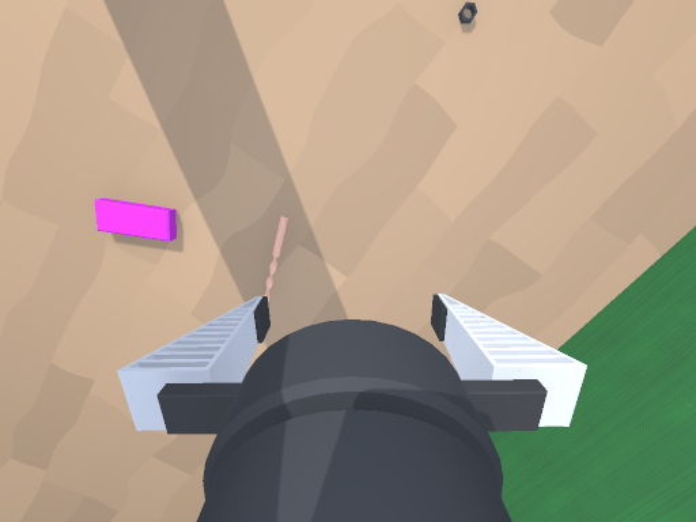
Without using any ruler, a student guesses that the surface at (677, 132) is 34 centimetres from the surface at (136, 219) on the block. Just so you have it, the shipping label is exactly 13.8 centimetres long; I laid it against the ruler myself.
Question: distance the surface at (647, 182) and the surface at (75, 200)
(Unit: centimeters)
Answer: 44.9 centimetres

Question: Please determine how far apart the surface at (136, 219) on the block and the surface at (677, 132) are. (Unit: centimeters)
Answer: 41.1 centimetres

